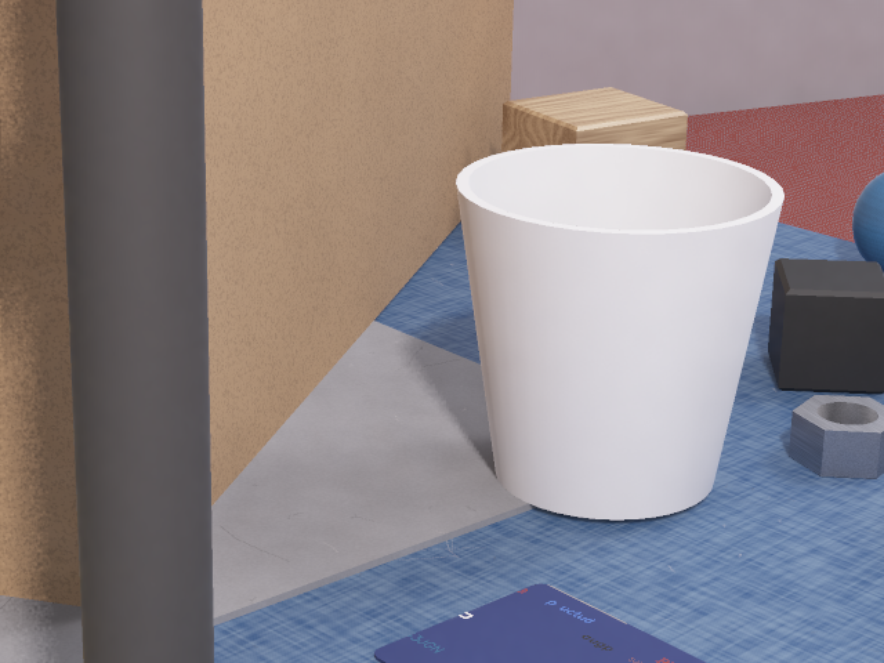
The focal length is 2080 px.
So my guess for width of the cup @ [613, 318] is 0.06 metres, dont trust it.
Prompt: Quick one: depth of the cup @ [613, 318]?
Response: I'd estimate 0.5 metres.

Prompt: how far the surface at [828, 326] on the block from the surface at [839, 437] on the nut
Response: About 0.06 metres, straight-line.

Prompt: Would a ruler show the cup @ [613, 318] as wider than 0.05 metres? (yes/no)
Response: yes

